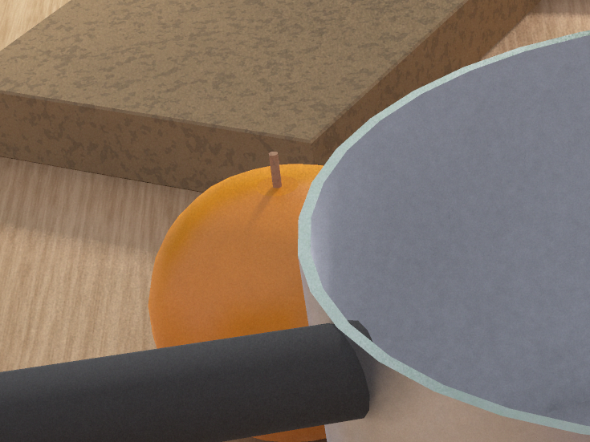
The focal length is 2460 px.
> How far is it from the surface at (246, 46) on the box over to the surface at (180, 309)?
~22.3cm
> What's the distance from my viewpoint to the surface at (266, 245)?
~66.4cm
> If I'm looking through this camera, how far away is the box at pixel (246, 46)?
~87.8cm
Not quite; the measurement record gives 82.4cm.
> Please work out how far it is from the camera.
82.4cm
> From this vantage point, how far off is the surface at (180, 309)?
~63.1cm
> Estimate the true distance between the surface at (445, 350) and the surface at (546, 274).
~3.5cm
